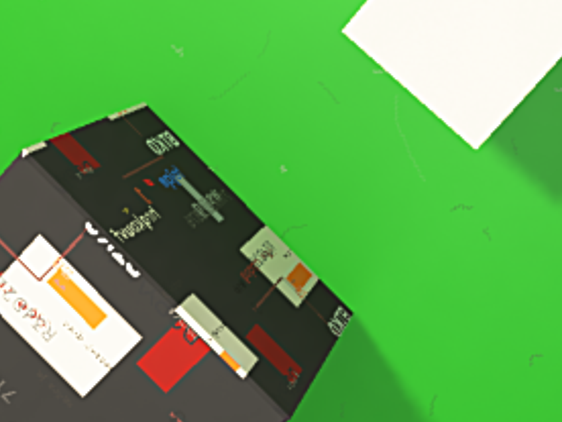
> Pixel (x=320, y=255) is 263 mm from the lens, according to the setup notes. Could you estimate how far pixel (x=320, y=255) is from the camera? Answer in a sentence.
That's 263 mm.
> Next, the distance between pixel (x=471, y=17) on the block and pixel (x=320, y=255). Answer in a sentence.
It comes to 78 mm.
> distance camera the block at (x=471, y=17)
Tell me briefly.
207 mm from the camera.
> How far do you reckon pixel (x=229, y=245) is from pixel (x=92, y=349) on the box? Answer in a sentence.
It comes to 41 mm.
